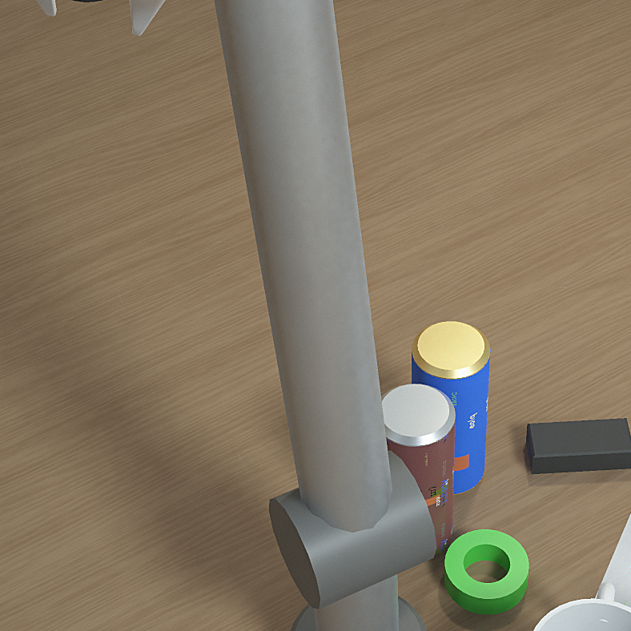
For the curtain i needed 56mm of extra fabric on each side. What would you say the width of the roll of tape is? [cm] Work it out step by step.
Distance from the camera: about 101.1 cm
Edge pixels: (444, 572), (528, 572)
Size in the image = 528 - 444 = 84 px
Focal length: about 1490 px
Actual size = distance from the camera * size in the image / focal length = 101.1 * 84 / 1490 = 5.7 cm
